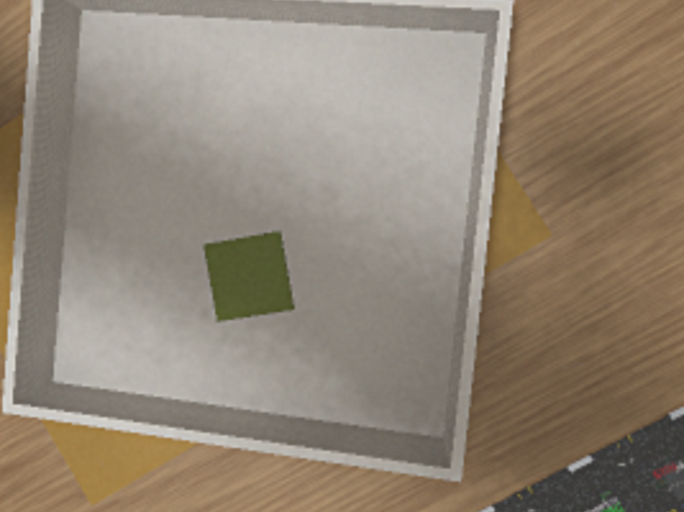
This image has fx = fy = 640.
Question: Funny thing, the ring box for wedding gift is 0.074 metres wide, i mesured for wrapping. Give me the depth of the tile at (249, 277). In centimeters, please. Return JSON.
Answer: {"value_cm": 39.3}

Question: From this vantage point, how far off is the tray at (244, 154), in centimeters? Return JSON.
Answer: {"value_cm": 38.9}

